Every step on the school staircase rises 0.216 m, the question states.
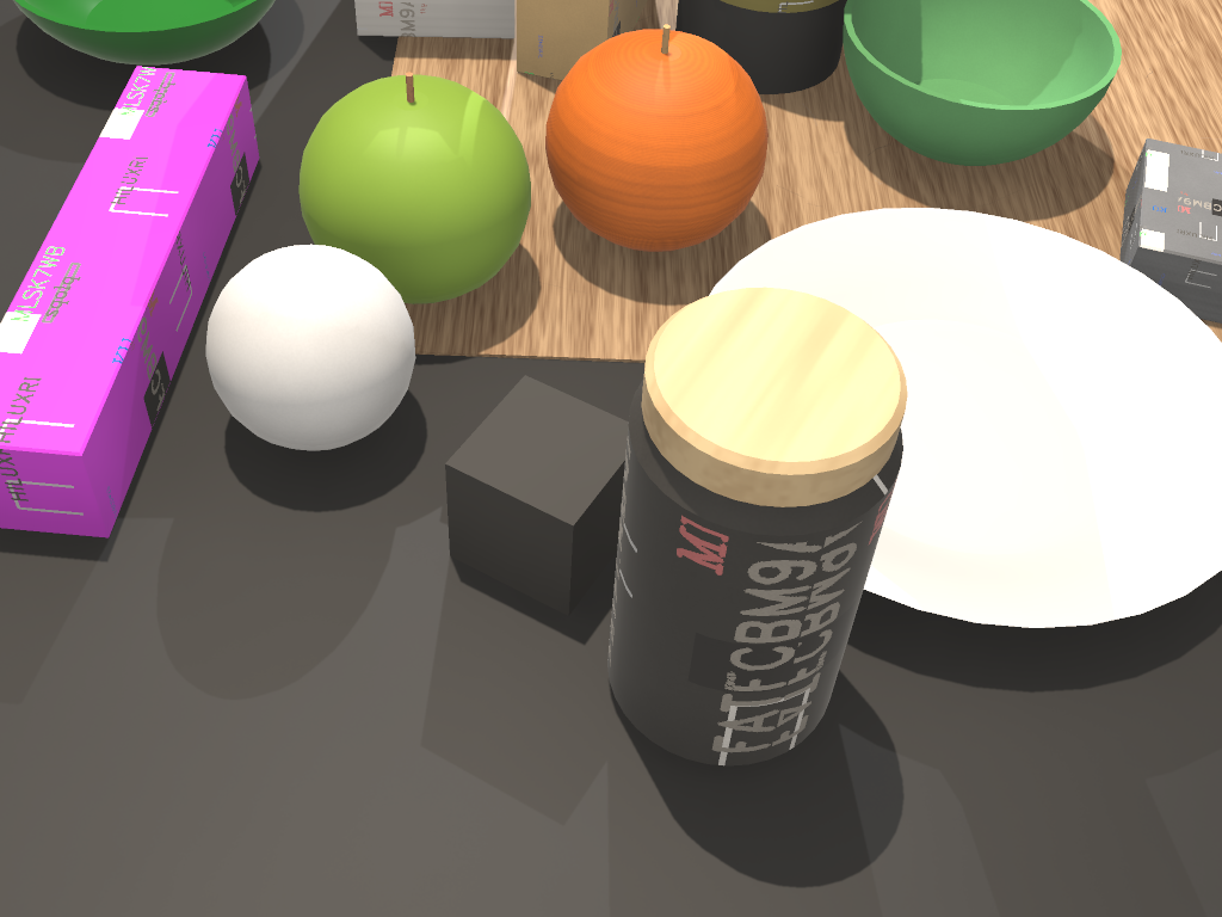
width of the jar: 0.063 m
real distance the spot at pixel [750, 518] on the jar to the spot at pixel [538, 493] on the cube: 0.104 m
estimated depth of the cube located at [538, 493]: 0.416 m
